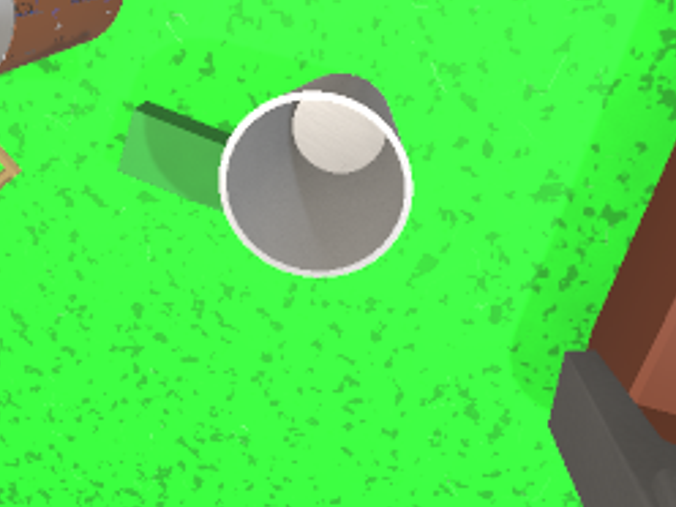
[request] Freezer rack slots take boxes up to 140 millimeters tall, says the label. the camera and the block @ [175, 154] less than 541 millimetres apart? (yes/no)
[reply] yes
